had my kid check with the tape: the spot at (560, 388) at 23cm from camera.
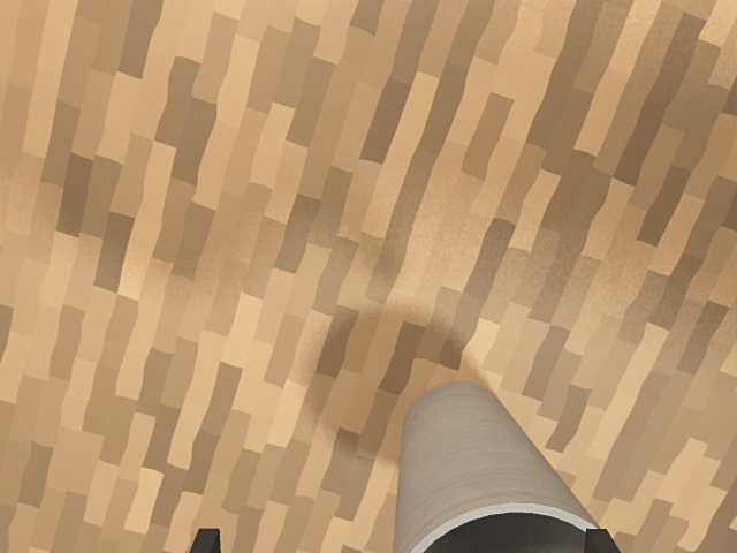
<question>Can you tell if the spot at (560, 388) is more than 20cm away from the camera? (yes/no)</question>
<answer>yes</answer>
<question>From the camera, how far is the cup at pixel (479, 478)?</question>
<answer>roughly 15cm</answer>
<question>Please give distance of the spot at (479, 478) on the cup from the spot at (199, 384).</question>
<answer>roughly 12cm</answer>
